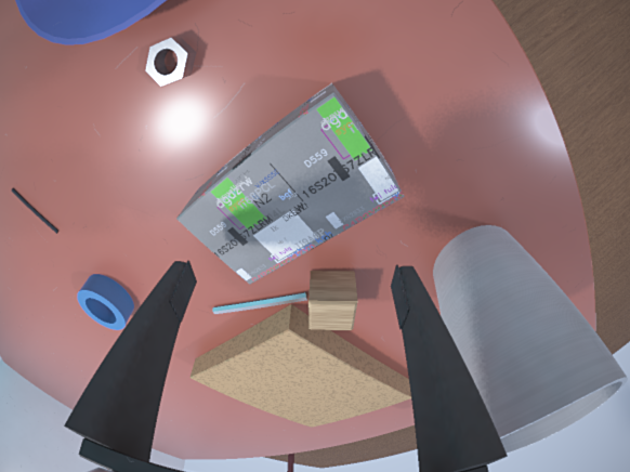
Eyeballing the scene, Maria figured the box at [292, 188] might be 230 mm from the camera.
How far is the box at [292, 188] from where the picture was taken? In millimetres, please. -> ~113 mm
